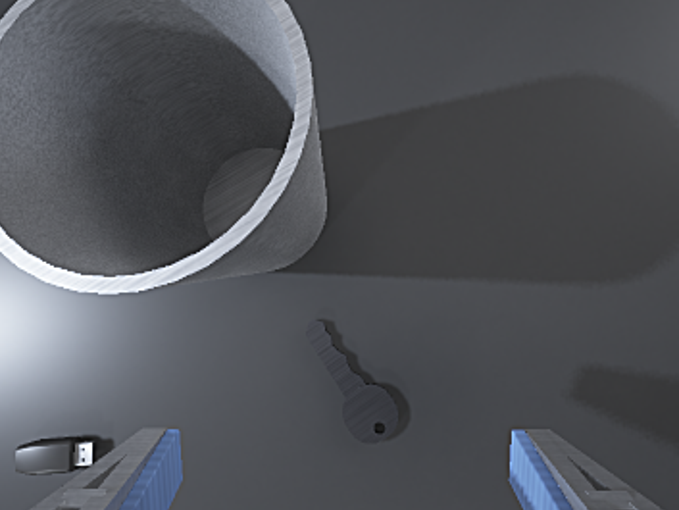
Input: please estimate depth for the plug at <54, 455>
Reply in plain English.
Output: The camera is separated from the plug at <54, 455> by 17.6 centimetres.
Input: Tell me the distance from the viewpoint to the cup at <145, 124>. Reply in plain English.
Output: The scene depth at the cup at <145, 124> is 14 centimetres.
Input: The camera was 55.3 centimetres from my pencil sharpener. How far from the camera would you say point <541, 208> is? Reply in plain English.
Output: The range from the camera to point <541, 208> is 17.2 centimetres.
